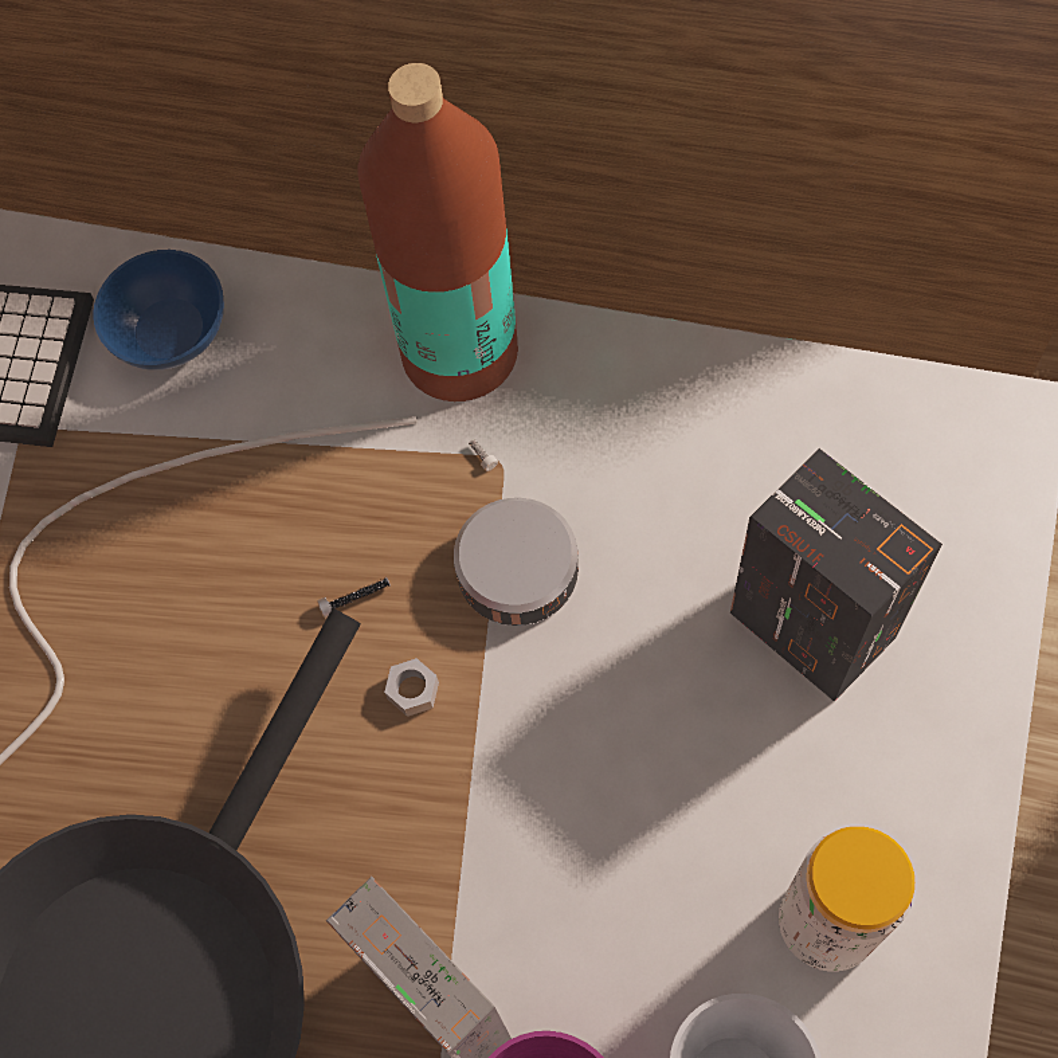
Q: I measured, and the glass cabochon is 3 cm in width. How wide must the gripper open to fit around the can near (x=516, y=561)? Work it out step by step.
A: Distance ≈ 110.1 cm
Opposite edges: (454, 561), (578, 561)
Size in the image = 578 - 454 = 124 px
Focal length ≈ 1620 px
Actual size = distance * size in the image / focal length = 110.1 * 124 / 1620 = 8.4 cm
